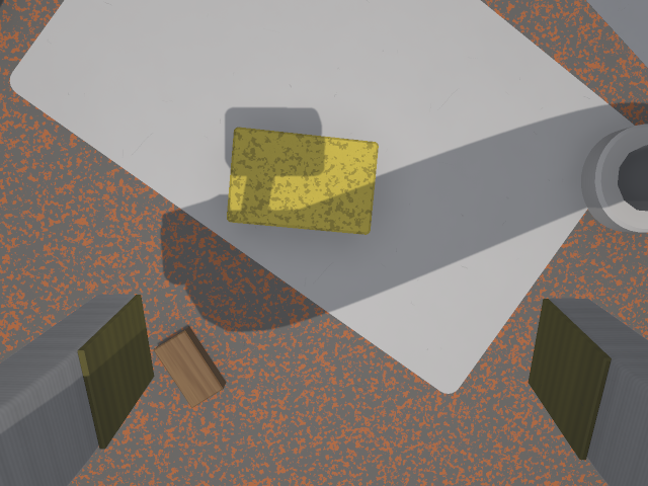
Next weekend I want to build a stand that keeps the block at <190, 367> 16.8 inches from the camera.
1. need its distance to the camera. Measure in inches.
13.1
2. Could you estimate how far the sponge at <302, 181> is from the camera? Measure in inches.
12.4
